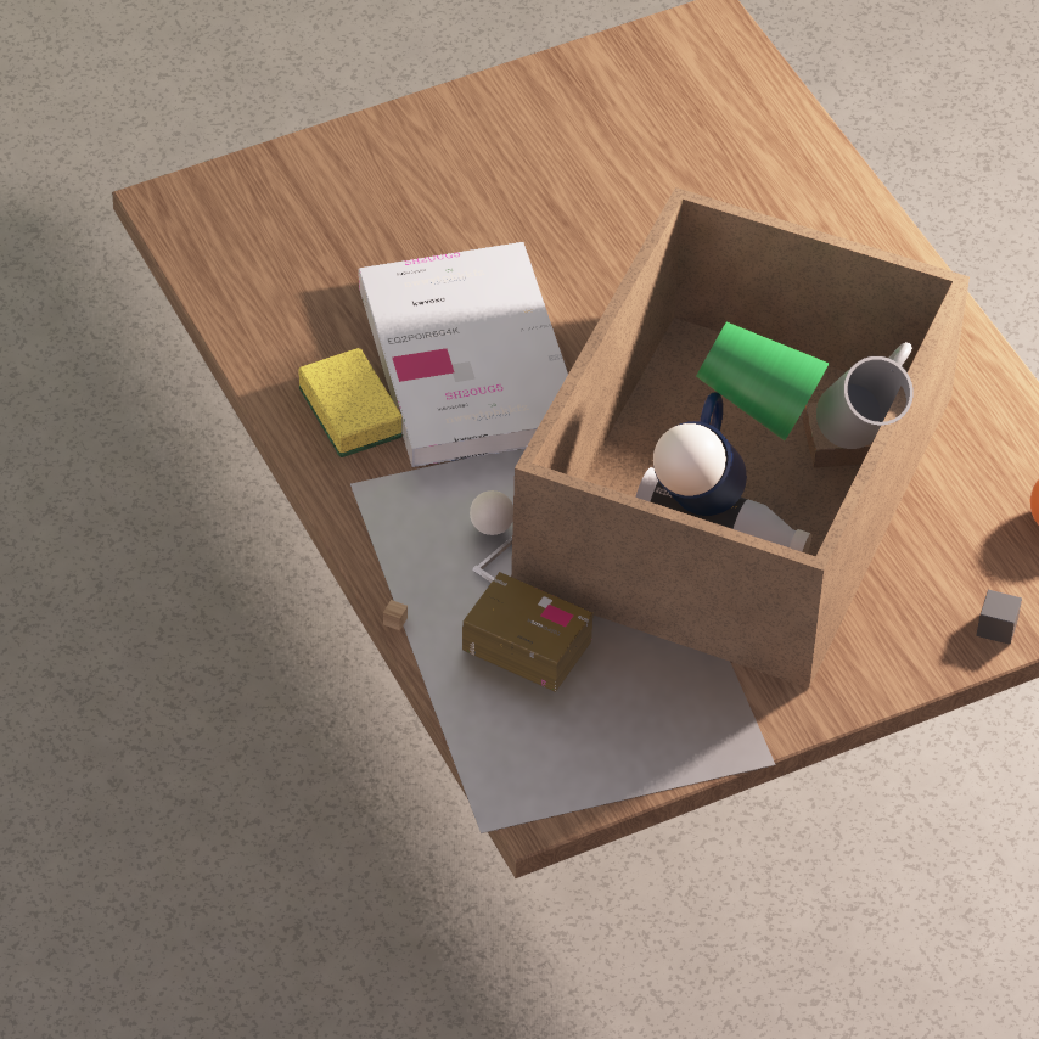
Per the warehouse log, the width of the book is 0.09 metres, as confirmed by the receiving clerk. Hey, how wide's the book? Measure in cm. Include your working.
Physical size: about 9.0 cm (as stated)
There's nothing to calculate: the width is 9.0 cm.
